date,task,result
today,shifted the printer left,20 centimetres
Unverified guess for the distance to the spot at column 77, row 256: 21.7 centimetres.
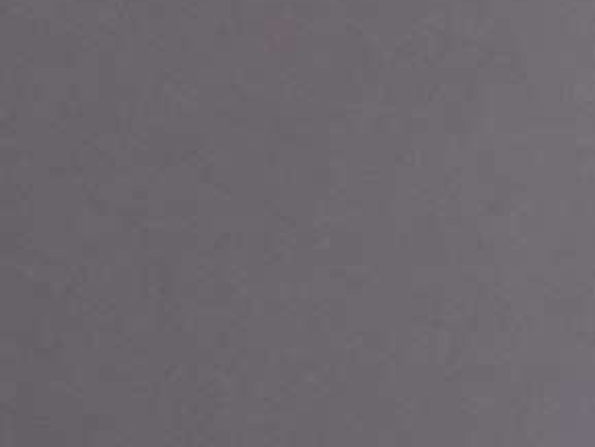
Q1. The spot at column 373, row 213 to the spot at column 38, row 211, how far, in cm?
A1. ~5.1 centimetres.

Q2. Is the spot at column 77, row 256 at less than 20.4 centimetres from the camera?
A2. Yes.

